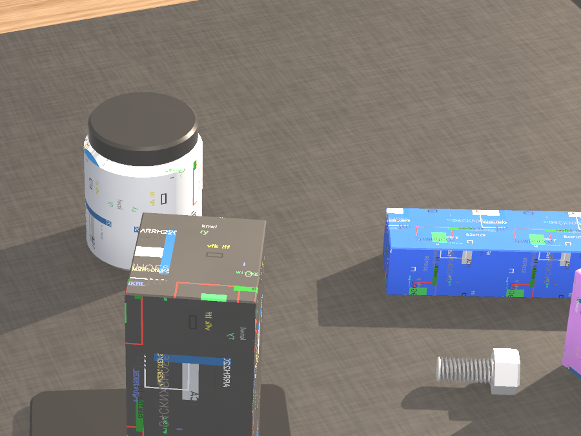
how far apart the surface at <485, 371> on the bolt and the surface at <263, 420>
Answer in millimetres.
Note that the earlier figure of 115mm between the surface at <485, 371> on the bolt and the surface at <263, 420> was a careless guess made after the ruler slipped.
Straight line: 142mm.
